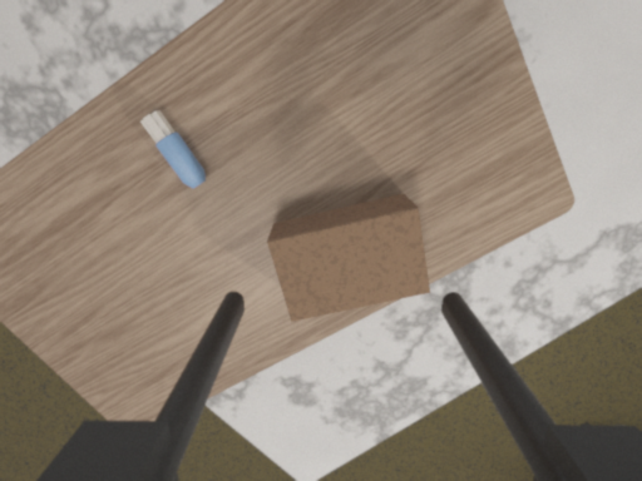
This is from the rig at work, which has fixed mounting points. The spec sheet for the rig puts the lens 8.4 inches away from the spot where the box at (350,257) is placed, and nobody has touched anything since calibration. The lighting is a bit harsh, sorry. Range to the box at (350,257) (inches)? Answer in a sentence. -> Seen from the camera, the box at (350,257) lies at a depth of 8.4 inches.
